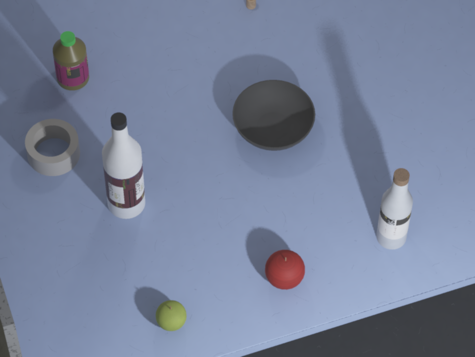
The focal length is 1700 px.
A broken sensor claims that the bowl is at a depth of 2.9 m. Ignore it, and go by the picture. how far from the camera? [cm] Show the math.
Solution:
Real size ≈ 16.9 cm
Opposite edges: (232, 115), (314, 115)
Size in pixels = 314 - 232 = 82 px
Distance from the camera = focal length * real size / size in pixels = 1700 * 16.9 / 82 = 350.4 cm
